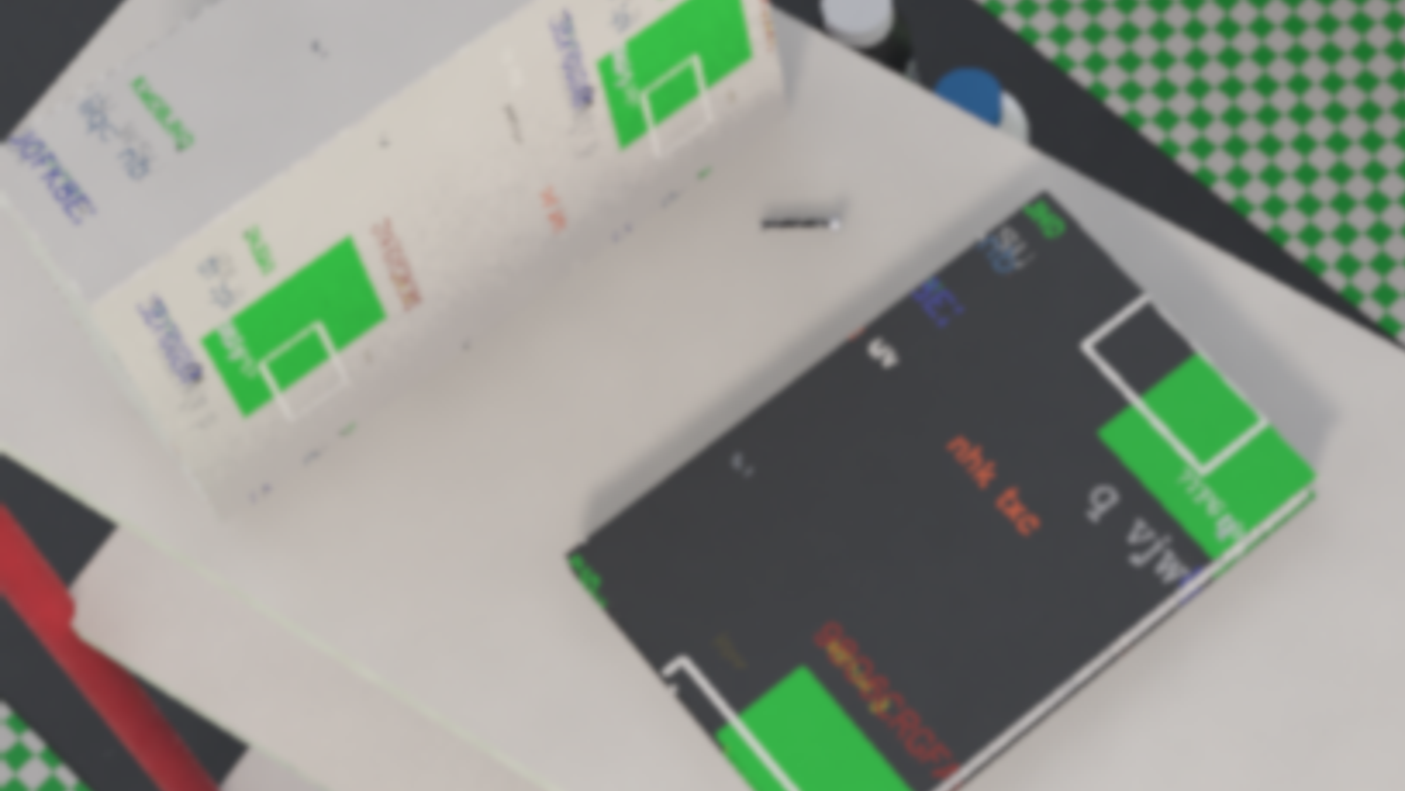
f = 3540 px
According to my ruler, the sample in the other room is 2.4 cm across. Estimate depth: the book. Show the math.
True size ~ 12.5 cm
Endpoints: (815, 366), (1080, 689)
Apparent size = sqrt((1080 - 815)**2 + (689 - 366)**2) = 418 px
Distance from the camera = focal length * true size / apparent size = 3540 * 12.5 / 418 = 105.9 cm
